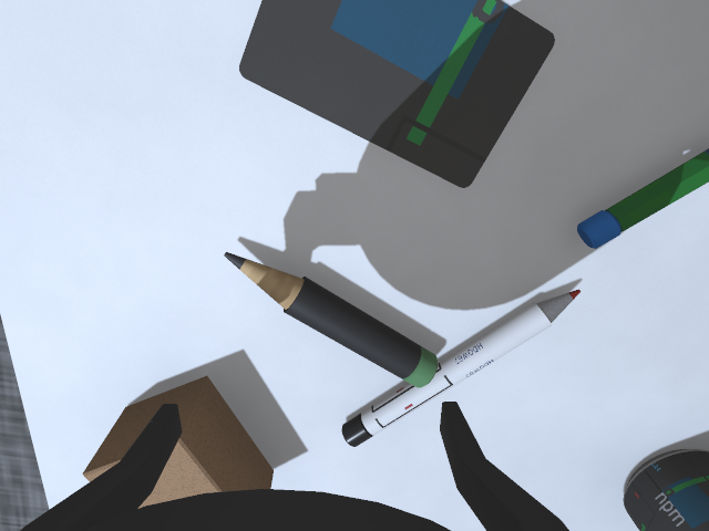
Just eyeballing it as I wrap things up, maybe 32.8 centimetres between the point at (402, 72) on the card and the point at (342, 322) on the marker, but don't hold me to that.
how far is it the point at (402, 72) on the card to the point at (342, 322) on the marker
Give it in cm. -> Roughly 8.7 centimetres
